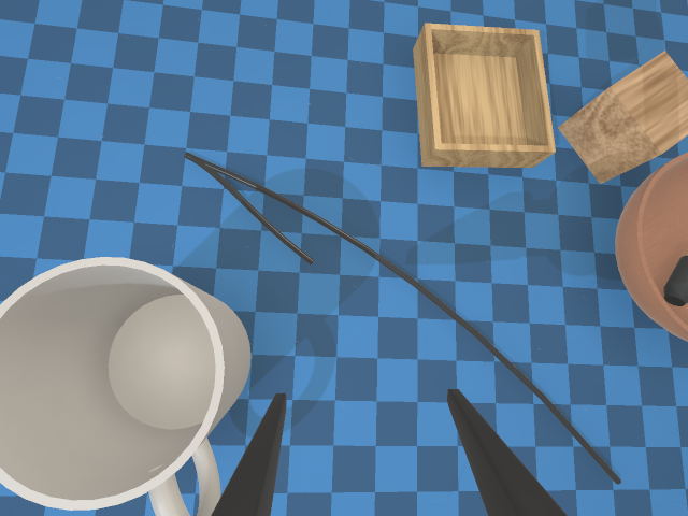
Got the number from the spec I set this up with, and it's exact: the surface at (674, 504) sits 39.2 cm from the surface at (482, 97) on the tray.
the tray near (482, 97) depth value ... 39.8 cm
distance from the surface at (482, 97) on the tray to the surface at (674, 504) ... 39.2 cm
